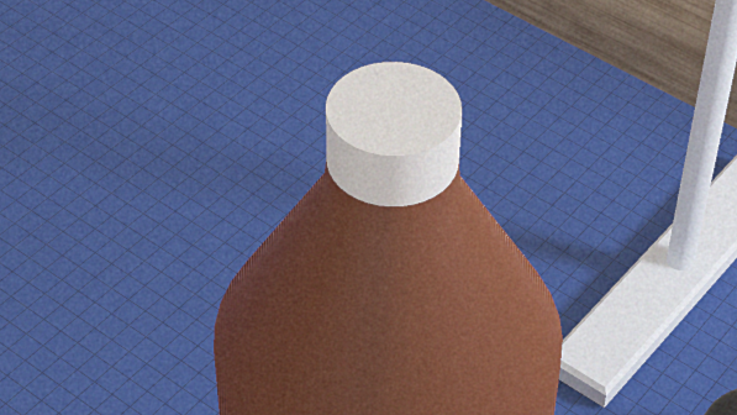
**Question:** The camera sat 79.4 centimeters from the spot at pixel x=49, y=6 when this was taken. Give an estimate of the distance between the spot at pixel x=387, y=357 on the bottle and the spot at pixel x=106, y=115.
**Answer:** About 41 centimeters

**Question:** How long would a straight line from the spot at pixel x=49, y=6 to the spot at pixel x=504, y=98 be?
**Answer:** About 21.4 centimeters

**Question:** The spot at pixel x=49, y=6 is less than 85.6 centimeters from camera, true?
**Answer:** Yes

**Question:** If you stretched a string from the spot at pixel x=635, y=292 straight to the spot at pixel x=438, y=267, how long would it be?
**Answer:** About 32.3 centimeters

